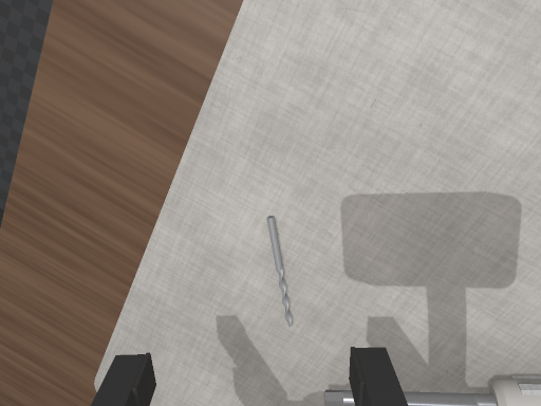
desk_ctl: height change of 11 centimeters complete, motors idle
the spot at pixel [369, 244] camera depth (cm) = 18.2
